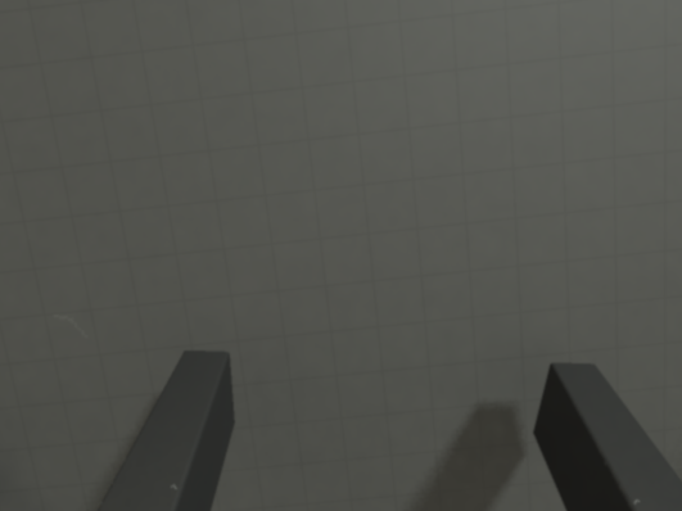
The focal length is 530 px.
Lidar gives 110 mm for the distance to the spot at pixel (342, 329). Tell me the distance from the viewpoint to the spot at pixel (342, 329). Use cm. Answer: 11
